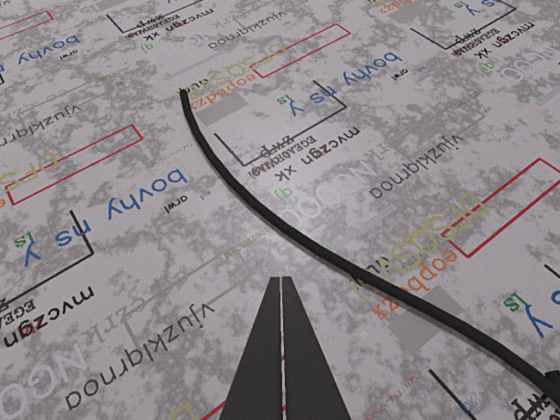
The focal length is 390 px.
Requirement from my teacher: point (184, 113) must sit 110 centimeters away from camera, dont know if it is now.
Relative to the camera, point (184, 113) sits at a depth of 31.7 centimeters.
